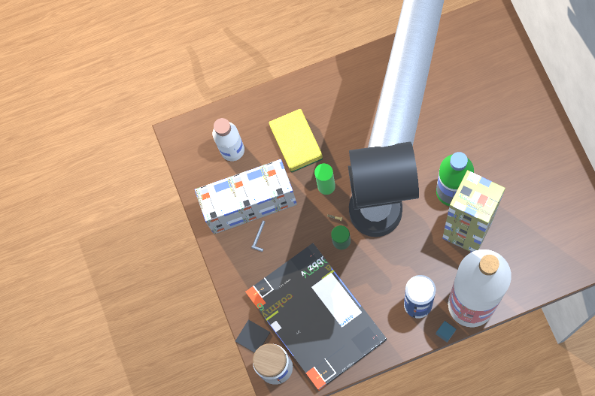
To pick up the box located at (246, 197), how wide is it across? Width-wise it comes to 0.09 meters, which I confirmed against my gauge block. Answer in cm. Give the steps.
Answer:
Real span ≈ 9.0 cm (your figure)
There's nothing to calculate: the width is 9.0 cm.
